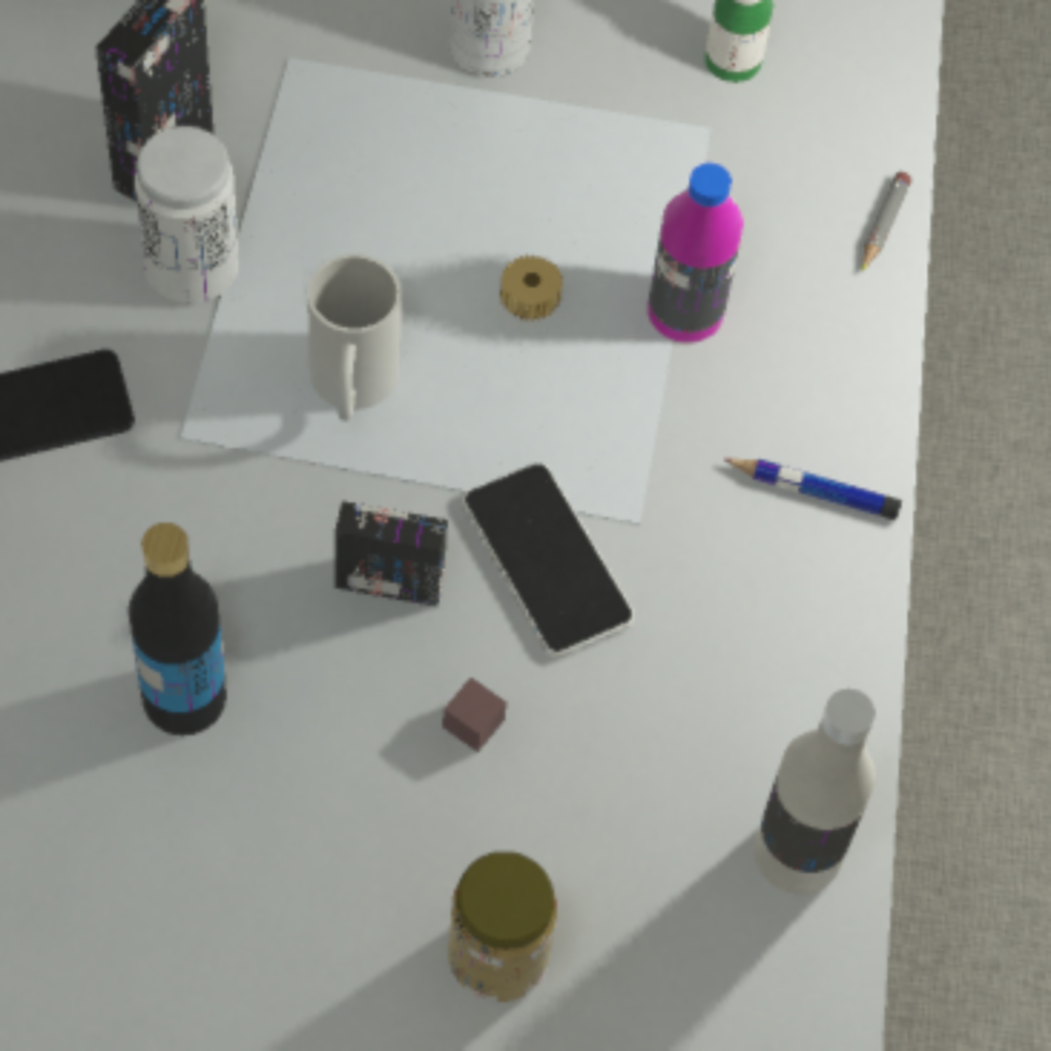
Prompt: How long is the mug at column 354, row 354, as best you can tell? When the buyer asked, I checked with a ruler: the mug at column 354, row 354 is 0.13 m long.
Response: It's 0.13 m.

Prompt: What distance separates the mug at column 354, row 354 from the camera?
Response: The depth is 2.18 m.

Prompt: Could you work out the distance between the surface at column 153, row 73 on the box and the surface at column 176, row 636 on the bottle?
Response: 0.52 m

